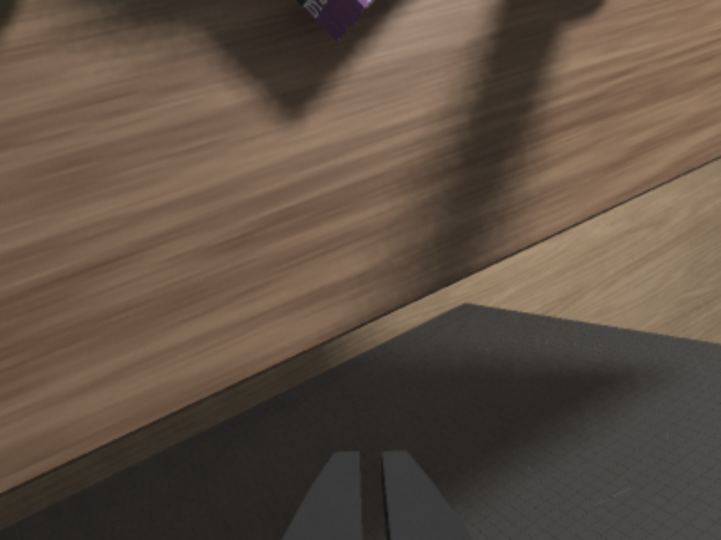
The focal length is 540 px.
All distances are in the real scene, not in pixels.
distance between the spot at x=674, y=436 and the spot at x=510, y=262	29 in
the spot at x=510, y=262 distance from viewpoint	50 in
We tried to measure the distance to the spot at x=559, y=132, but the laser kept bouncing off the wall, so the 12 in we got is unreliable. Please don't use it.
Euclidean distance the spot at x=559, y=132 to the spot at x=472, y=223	3 in
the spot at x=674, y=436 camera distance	22 in
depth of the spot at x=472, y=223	11 in
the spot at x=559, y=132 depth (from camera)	11 in
